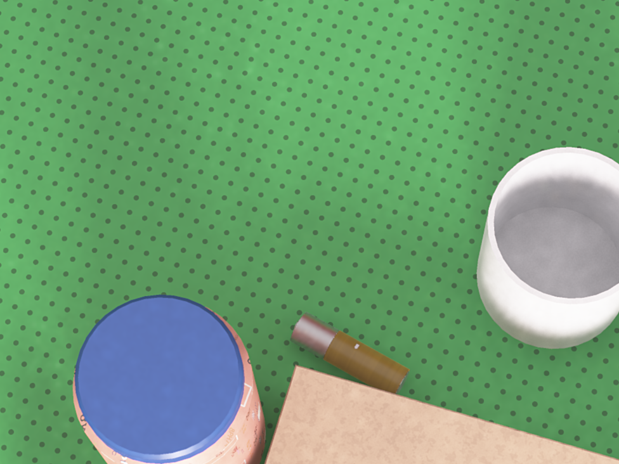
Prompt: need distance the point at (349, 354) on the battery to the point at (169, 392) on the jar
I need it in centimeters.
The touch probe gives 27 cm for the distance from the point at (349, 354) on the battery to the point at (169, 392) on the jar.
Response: It comes to 27 cm.

